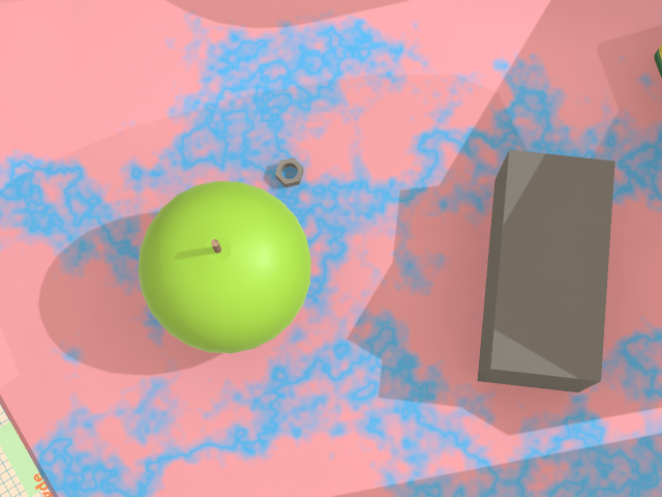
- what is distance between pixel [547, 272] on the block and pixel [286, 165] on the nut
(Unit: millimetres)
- About 110 mm.
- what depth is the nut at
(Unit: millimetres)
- About 453 mm.
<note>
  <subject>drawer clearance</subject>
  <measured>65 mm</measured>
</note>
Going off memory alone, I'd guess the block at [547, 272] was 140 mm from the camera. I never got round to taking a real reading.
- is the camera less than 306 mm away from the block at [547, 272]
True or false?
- False.
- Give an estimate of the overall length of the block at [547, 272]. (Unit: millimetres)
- About 83 mm.
